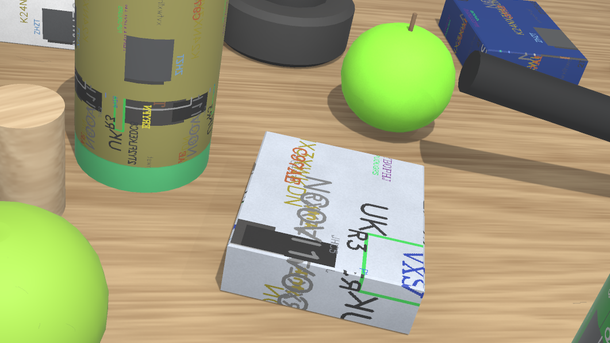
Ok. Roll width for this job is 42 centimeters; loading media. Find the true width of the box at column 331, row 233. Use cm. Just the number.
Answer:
7.9
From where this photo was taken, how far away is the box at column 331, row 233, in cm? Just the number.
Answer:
31
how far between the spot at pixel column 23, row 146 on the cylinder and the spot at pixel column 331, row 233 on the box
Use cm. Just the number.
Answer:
13
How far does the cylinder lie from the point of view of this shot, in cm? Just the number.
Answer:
29.7
